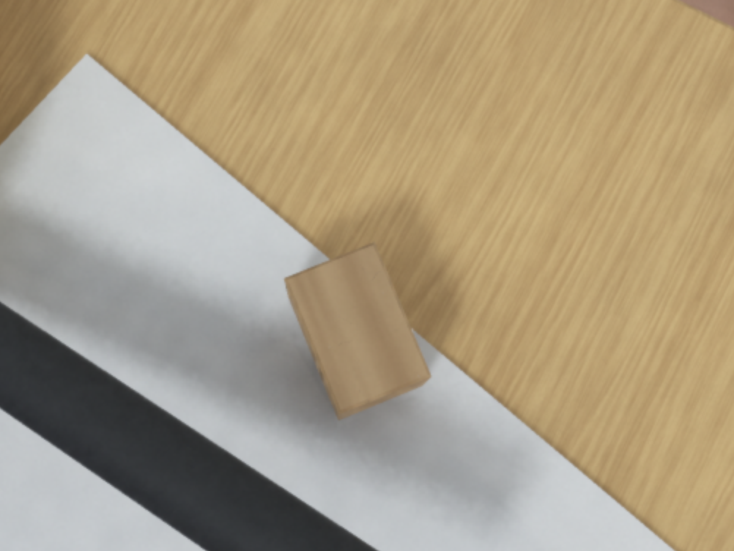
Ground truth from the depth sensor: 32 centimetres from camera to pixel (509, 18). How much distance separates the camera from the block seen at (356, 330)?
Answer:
27.1 centimetres.
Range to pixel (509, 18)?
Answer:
32 centimetres.
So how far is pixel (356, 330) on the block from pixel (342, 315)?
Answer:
0.5 centimetres.
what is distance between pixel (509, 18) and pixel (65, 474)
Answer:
16.8 centimetres.
